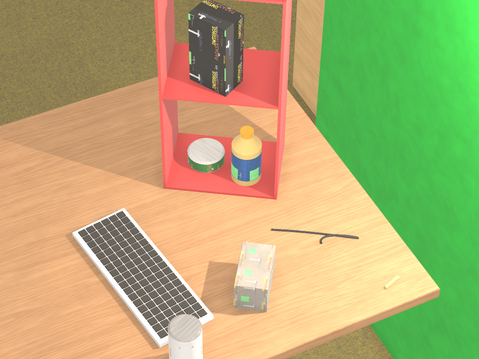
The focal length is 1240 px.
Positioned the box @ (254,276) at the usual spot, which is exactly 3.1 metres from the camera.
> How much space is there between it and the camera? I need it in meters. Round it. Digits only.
3.1
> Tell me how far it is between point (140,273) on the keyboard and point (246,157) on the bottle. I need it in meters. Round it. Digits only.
0.4
